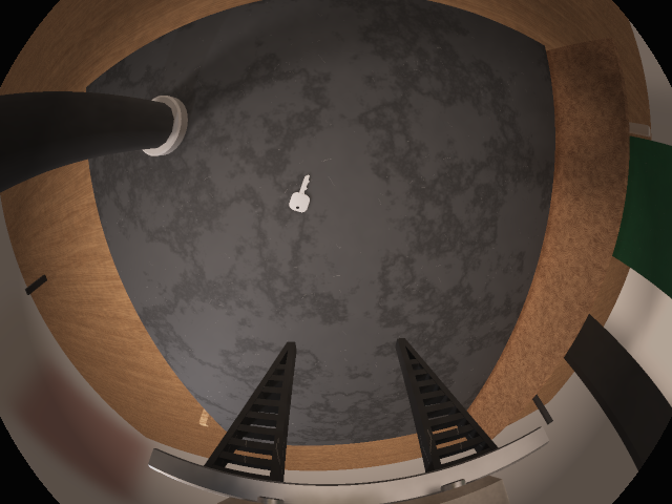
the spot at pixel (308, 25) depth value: 0.201 m
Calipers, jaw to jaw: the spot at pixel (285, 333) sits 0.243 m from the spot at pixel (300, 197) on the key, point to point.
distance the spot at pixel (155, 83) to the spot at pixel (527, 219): 0.666 m
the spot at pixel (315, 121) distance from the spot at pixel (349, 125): 0.043 m
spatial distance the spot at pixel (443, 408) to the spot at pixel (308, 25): 0.38 m
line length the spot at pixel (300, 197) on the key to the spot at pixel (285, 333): 0.243 m
